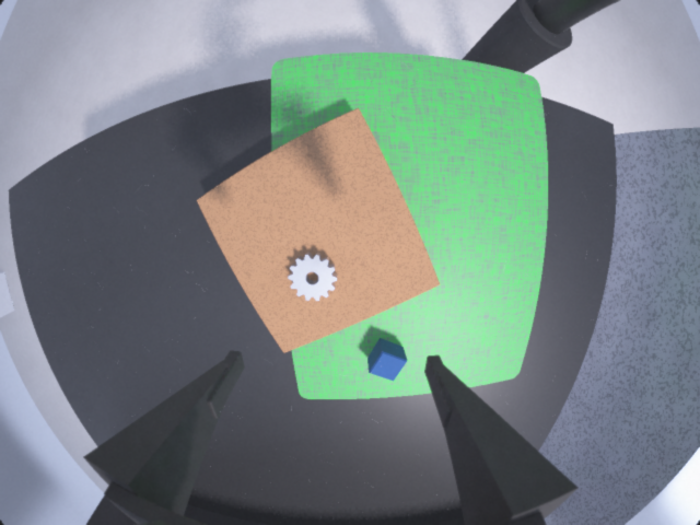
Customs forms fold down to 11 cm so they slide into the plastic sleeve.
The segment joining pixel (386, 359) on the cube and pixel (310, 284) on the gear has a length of 11.3 cm.
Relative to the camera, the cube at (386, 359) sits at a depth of 26.5 cm.
